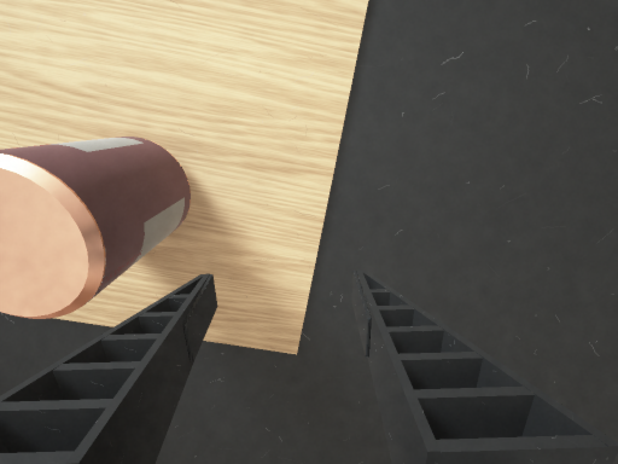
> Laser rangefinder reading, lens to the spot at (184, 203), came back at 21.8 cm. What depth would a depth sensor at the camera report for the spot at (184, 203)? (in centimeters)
21.8 centimeters
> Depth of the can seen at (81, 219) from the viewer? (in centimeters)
12.6 centimeters
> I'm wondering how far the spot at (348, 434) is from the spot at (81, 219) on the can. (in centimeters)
31 centimeters
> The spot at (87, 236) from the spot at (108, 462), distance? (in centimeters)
9.3 centimeters
